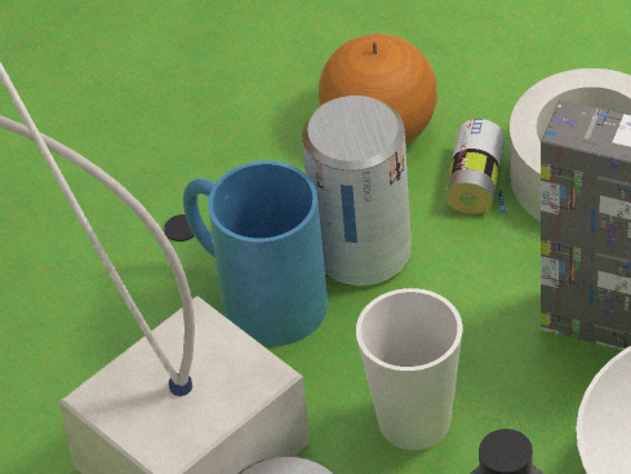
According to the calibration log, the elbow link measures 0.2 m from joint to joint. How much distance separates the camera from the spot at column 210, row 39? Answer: ~1.9 m
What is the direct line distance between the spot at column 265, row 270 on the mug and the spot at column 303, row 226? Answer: ~0.04 m
